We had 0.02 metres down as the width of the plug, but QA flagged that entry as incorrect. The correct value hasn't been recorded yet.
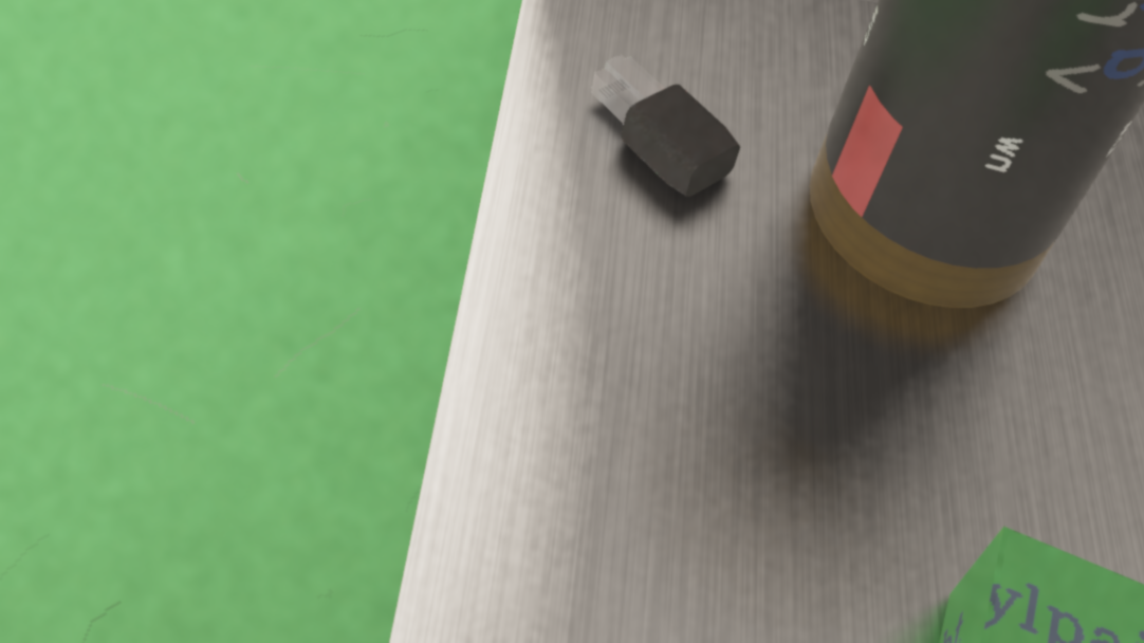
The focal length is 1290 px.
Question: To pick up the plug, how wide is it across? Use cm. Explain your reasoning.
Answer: Distance ≈ 30.7 cm
Opposite edges: (634, 151), (690, 94)
Size in the image = sqrt((690 - 634)^2 + (151 - 94)^2) = 80 px
True size = distance * size in the image / focal length = 30.7 * 80 / 1290 = 1.9 cm
